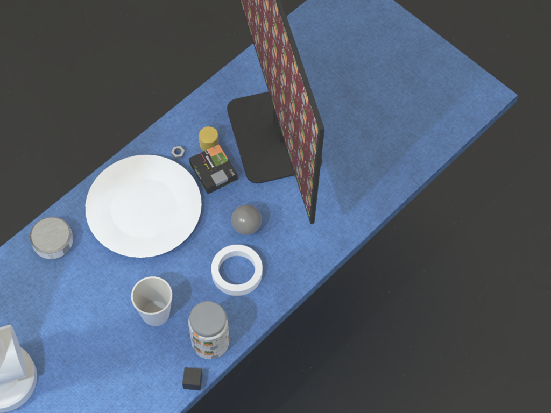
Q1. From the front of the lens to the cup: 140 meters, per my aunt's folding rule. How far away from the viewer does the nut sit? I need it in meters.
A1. 2.31 meters

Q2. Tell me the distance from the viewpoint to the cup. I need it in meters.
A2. That 140 meters doesn't fit this picture. I'd estimate 2.14 meters.

